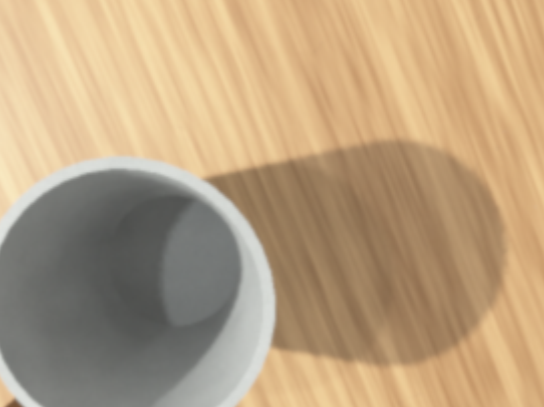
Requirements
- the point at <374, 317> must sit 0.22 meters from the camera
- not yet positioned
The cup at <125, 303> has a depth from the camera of 0.301 meters.
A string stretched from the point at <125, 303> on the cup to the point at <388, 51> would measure 0.13 meters.
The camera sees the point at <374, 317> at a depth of 0.304 meters.
